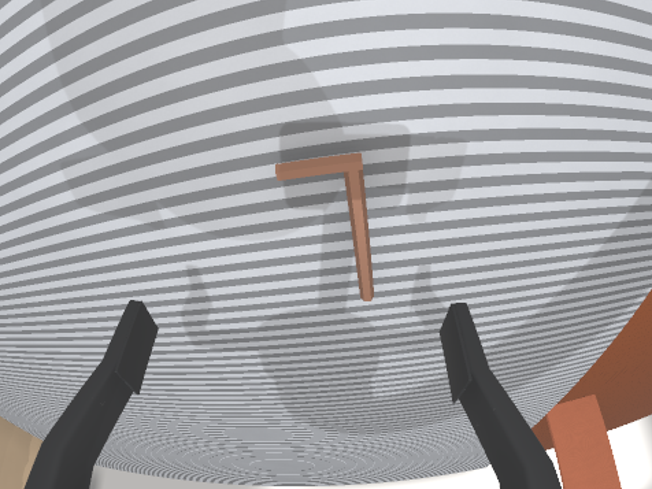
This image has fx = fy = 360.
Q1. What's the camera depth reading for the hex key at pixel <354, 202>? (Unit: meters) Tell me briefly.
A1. 0.143 metres from the camera.

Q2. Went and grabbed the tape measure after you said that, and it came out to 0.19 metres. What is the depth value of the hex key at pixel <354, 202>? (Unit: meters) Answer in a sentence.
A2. It's 0.19 metres away.

